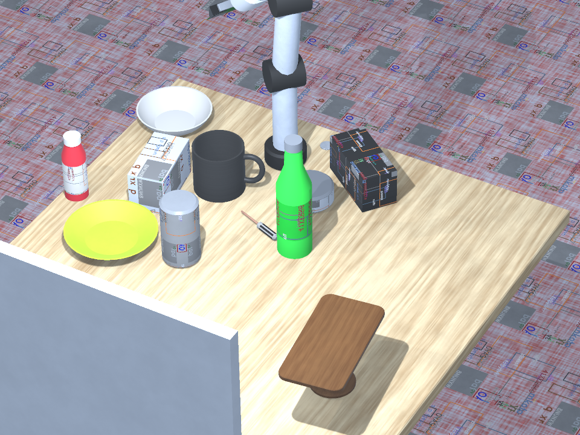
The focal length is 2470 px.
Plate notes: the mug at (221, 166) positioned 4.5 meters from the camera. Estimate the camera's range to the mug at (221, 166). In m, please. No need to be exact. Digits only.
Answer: 4.5
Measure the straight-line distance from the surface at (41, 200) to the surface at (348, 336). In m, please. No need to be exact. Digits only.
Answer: 1.7
